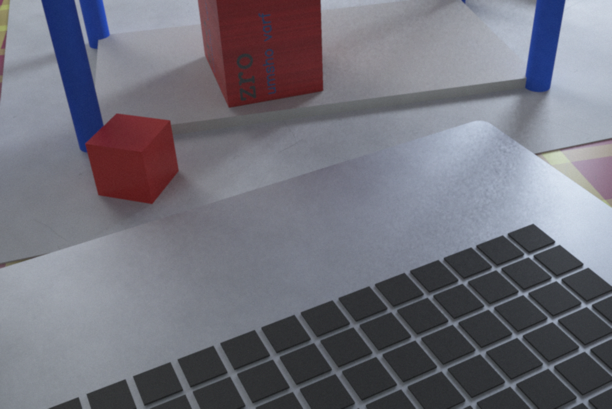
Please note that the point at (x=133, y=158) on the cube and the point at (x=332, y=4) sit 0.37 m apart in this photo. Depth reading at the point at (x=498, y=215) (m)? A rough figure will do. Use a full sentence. Relative to the camera, the point at (x=498, y=215) sits at a depth of 0.44 m.
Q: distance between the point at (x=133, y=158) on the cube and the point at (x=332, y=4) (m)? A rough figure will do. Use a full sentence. The vector from the point at (x=133, y=158) on the cube to the point at (x=332, y=4) has a length of 0.37 m.
